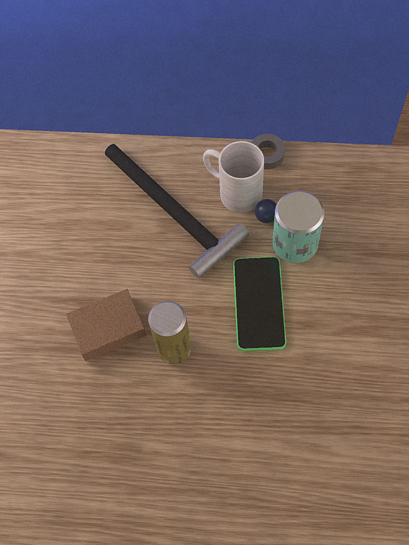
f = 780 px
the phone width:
0.074 metres
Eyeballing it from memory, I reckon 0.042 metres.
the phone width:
0.074 metres
